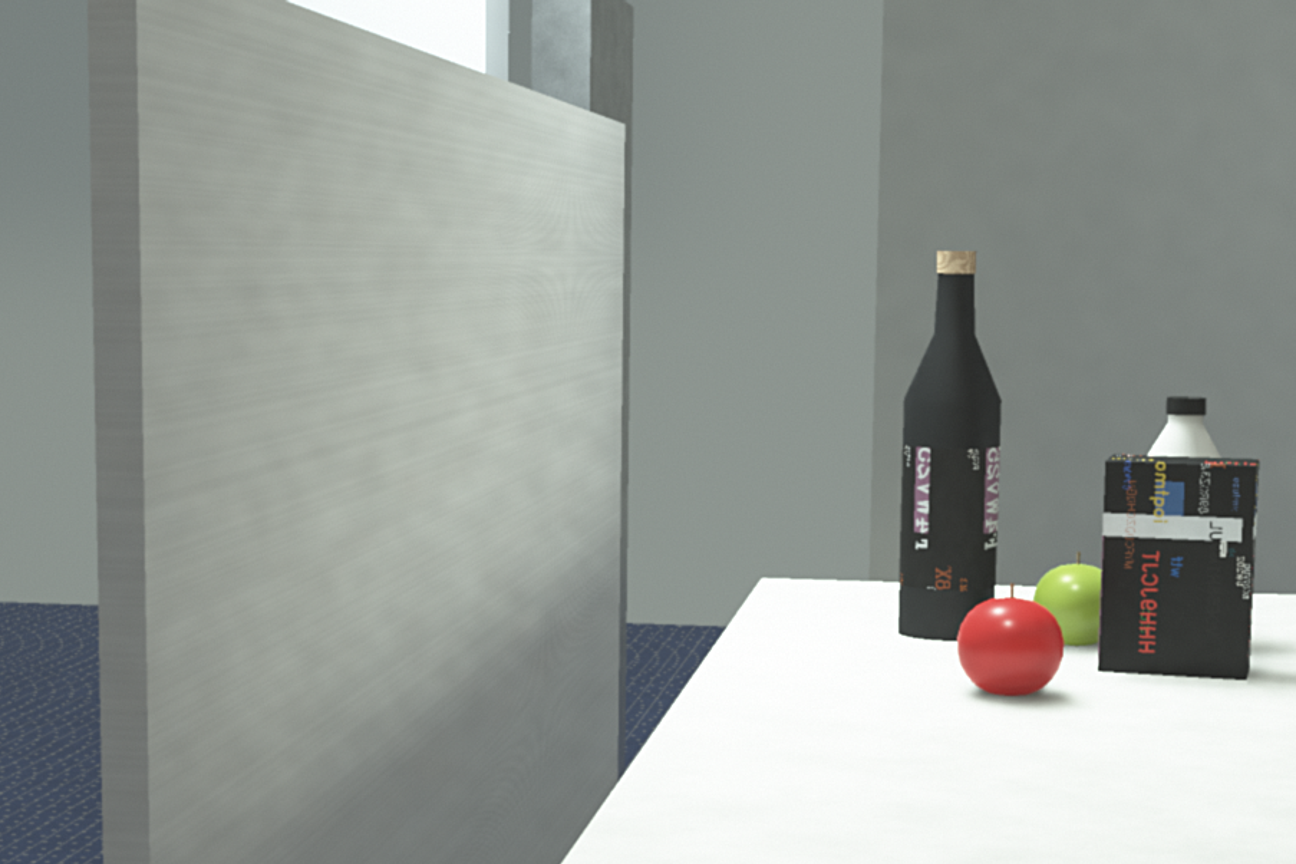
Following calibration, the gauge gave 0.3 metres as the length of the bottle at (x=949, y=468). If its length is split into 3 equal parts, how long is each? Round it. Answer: 0.1 metres
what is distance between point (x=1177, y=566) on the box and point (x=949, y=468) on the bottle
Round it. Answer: 0.2 metres
